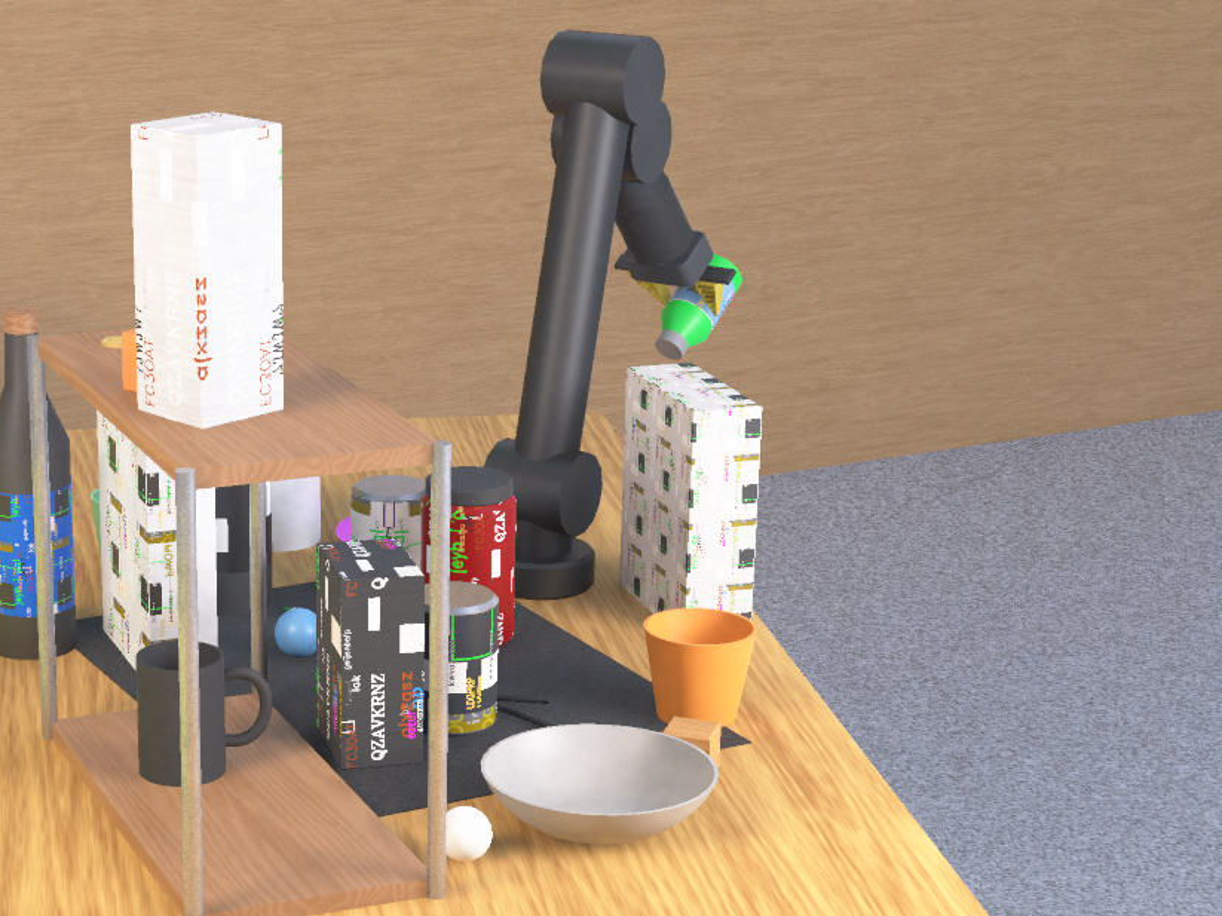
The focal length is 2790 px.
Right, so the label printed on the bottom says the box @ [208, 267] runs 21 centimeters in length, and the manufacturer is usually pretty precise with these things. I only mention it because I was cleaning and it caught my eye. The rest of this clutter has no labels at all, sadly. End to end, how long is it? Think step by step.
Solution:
Physical size ≈ 21.0 cm (as stated)
Answer: 21.0 cm
